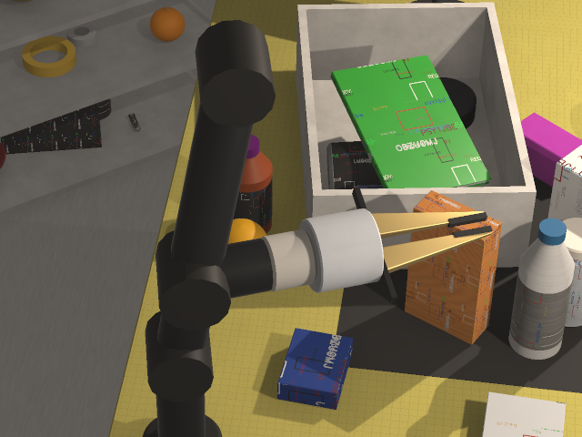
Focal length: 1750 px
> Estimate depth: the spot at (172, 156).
Approx. 3.68m
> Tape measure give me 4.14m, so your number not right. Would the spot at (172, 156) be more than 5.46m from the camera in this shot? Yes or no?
No
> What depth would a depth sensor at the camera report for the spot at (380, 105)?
Approx. 2.42m
